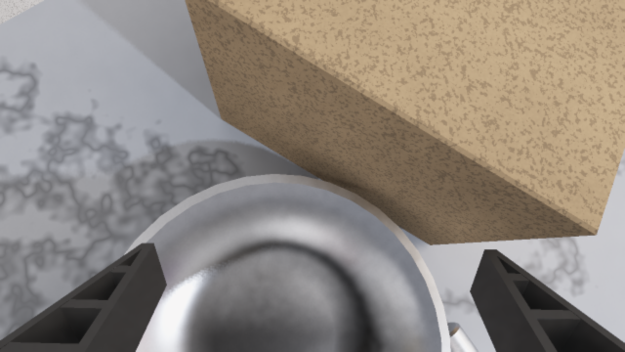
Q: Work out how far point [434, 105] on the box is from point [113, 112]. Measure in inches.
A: 5
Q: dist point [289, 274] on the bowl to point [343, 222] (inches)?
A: 1
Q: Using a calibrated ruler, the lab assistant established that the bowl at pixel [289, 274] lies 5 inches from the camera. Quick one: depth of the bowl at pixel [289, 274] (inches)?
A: 5
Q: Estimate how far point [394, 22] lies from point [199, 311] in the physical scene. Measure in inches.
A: 4
